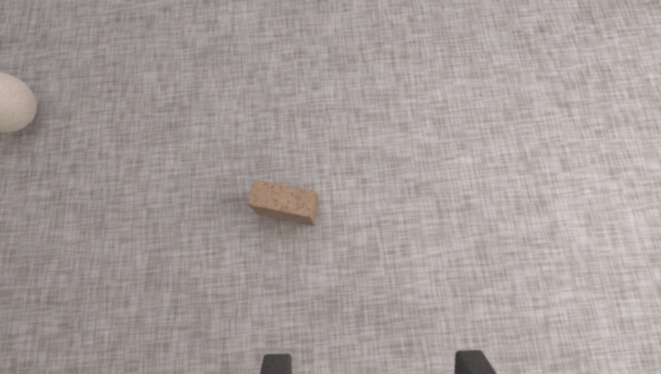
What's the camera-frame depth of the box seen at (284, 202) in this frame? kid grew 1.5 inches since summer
15.4 inches

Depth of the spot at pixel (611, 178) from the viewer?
17 inches

